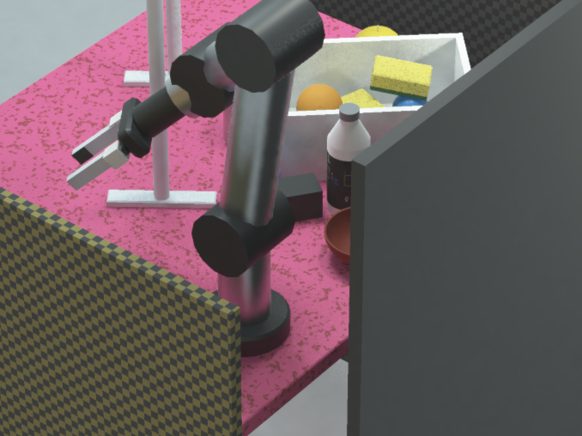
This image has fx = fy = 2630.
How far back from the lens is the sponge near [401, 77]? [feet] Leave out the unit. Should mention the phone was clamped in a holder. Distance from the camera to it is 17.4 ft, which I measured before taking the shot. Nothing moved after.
17.4
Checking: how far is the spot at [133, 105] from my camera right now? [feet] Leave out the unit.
16.1
